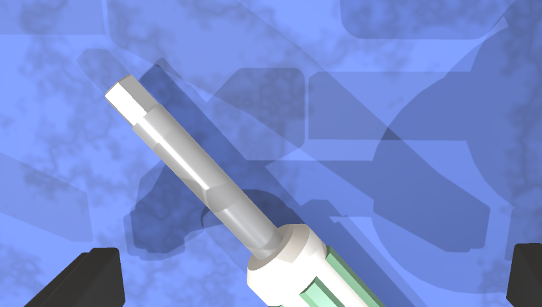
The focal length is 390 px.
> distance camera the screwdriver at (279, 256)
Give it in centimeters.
9.8
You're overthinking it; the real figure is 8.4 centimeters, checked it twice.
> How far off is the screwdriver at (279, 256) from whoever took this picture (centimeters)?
8.4
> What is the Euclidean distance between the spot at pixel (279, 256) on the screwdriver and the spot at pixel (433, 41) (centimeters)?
5.8
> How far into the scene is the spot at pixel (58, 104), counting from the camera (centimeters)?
9.5
